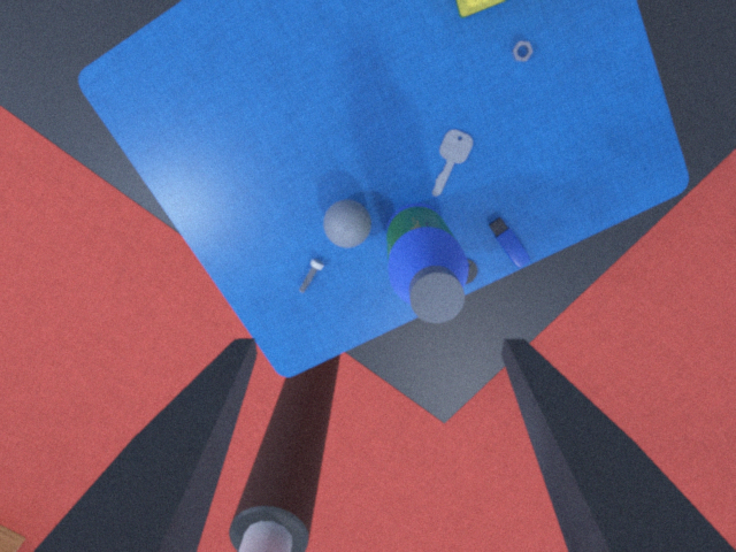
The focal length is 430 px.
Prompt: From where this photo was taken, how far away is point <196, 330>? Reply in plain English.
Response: About 114.8 cm from the camera.

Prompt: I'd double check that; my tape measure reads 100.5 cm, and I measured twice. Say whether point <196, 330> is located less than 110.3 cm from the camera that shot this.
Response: Yes

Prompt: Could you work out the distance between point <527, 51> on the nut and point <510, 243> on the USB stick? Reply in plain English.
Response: Straight line: 13.1 cm.

